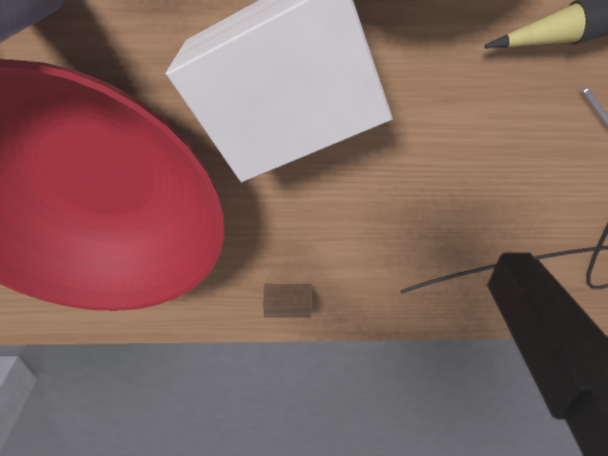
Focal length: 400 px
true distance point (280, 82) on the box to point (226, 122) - 30 mm
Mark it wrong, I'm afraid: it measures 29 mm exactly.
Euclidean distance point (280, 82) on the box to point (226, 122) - 29 mm
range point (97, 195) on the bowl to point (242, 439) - 2376 mm
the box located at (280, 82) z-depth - 158 mm
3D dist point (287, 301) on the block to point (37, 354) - 1785 mm
